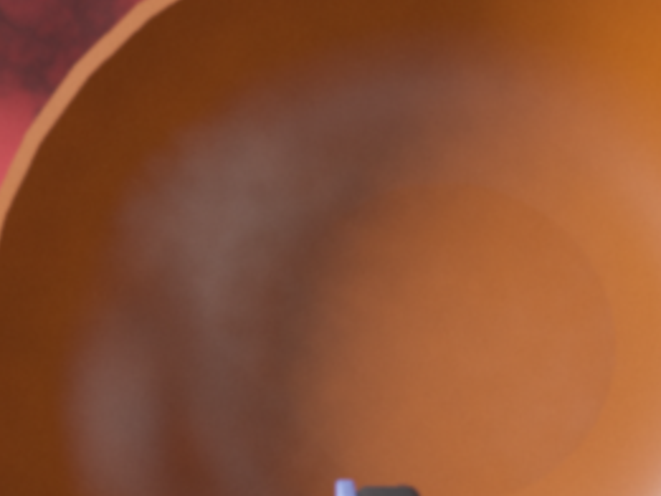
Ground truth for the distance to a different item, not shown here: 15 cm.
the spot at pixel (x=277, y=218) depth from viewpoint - 25.3 cm
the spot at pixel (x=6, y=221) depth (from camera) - 21 cm
